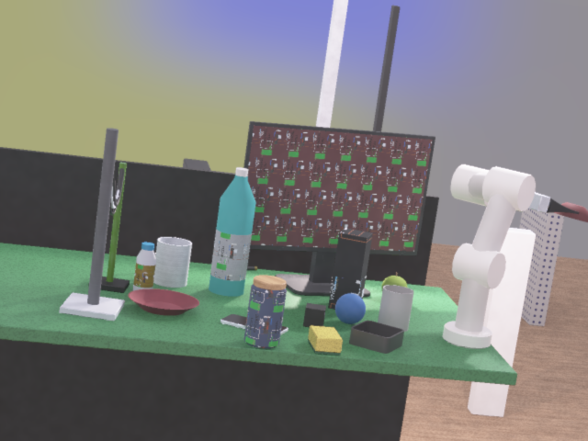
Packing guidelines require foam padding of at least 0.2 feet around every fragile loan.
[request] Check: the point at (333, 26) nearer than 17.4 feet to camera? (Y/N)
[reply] N
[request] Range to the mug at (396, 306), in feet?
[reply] about 10.7 feet
